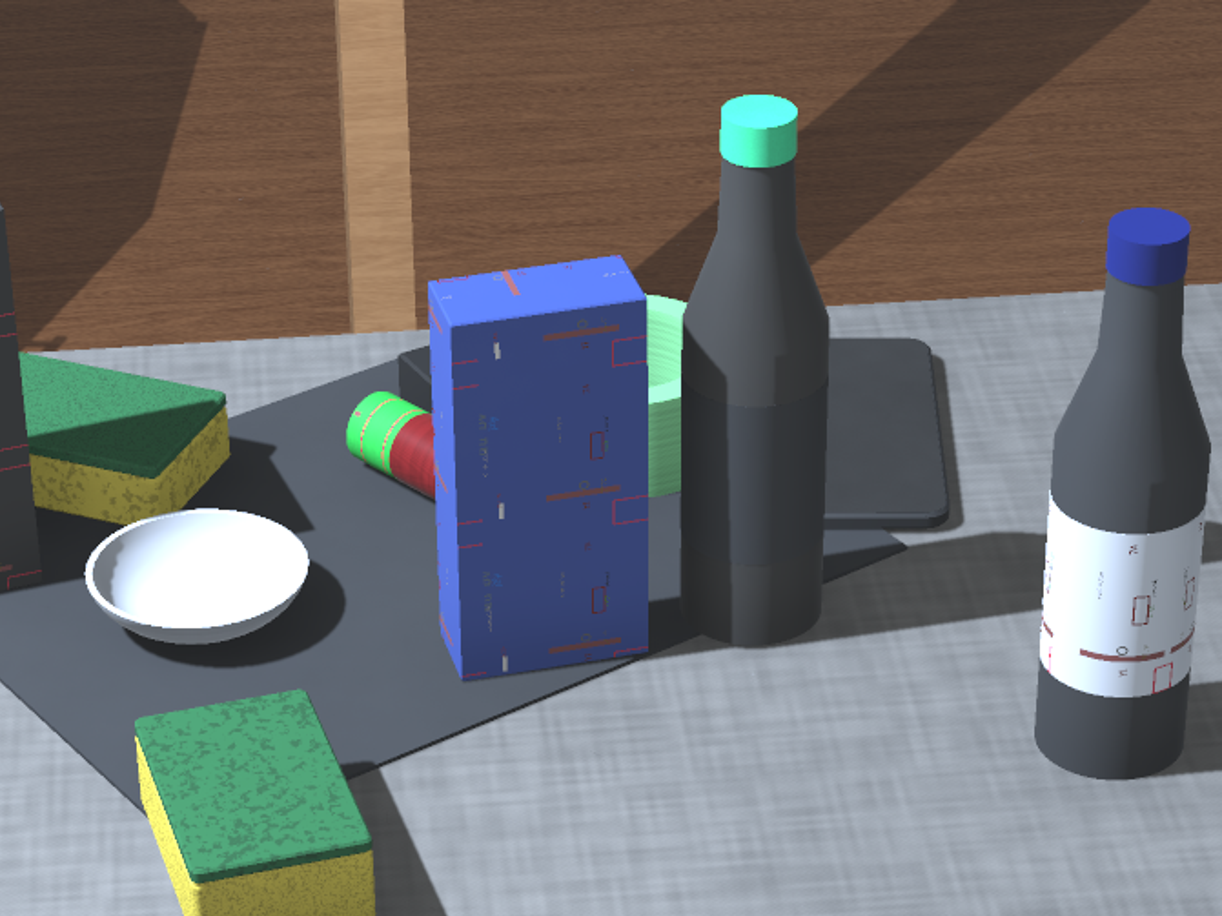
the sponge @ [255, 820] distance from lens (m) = 1.49
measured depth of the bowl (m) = 1.7
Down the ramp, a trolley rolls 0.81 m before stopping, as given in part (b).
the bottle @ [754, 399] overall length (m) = 0.24
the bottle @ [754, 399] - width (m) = 0.06
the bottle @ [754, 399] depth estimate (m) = 1.58
